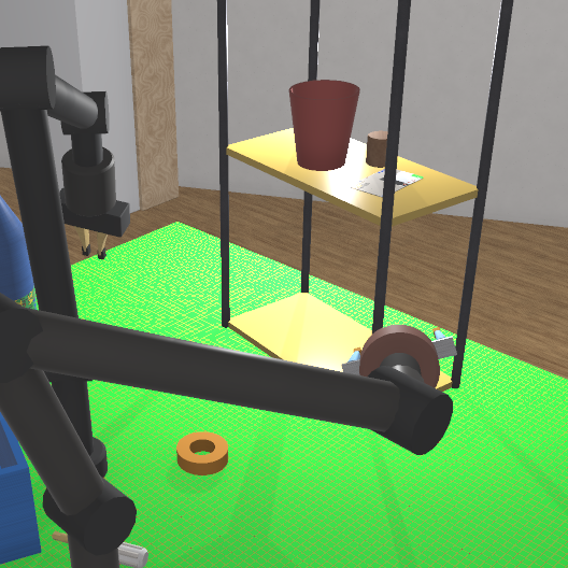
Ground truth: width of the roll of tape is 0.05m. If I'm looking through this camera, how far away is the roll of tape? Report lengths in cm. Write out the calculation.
Physical size ≈ 5.0 cm (from the question)
Endpoints: (176, 453), (227, 453)
Apparent size = 227 - 176 = 51 px
Focal length ≈ 950 px
Depth = focal length · physical size / apparent size = 950 · 5.0 / 51 = 93.1 cm
